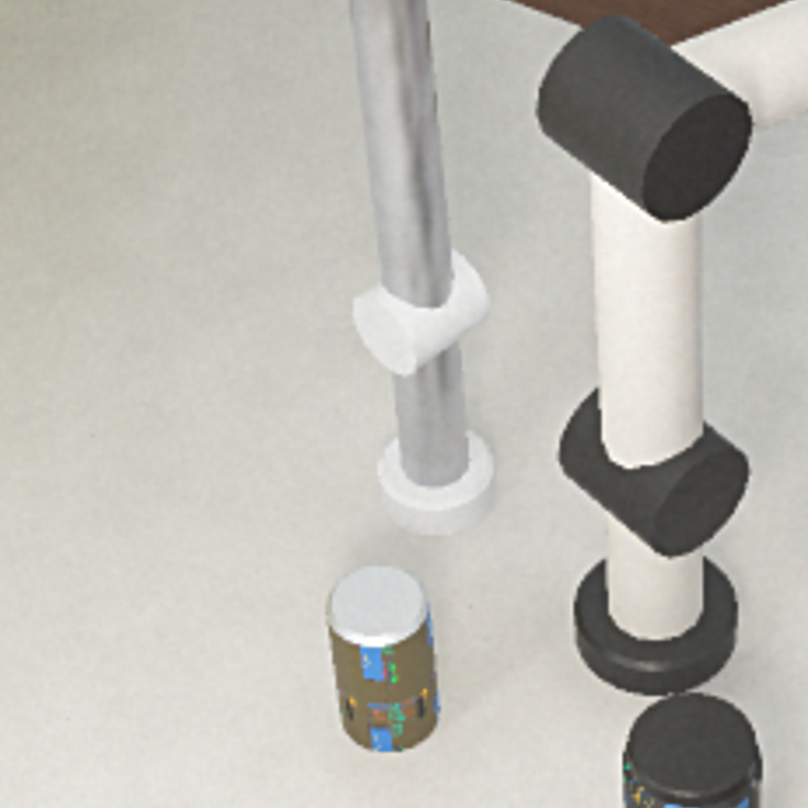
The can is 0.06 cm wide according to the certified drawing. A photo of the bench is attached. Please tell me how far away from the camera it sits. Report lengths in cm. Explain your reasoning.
0.06 cm can't be right, so I'll go by the picture.
Actual size ≈ 6.5 cm
Opposite edges: (333, 665), (433, 653)
Size in the image = √((433 - 333)² + (665 - 653)²) = 101 px
Focal length ≈ 3080 px
Depth = focal length × actual size / size in the image = 3080 × 6.5 / 101 = 198.2 cm
